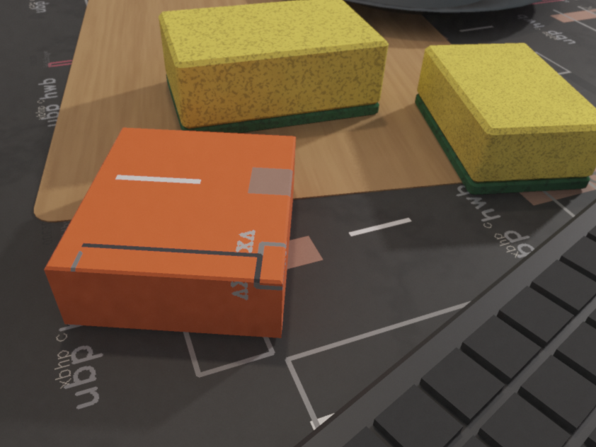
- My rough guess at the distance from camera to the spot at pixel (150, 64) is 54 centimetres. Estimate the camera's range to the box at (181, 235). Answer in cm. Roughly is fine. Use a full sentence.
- Along the camera's viewing axis, the box at (181, 235) is 17 centimetres out.
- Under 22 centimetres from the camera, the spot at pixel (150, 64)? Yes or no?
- no
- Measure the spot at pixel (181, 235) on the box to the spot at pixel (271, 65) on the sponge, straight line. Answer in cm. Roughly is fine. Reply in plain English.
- Straight-line distance, the spot at pixel (181, 235) on the box to the spot at pixel (271, 65) on the sponge: 11 centimetres.
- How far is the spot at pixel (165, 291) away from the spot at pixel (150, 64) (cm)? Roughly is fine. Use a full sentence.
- Going straight from the spot at pixel (165, 291) to the spot at pixel (150, 64) covers 21 centimetres.
